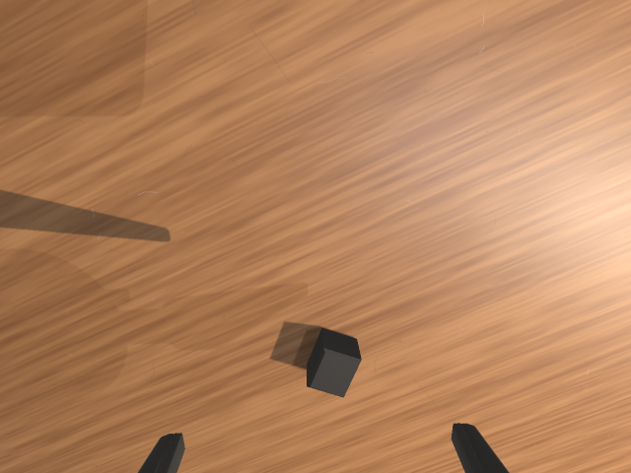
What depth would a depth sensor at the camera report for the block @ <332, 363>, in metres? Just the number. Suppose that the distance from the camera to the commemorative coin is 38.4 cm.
0.203
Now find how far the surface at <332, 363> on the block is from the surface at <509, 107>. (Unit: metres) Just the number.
0.156
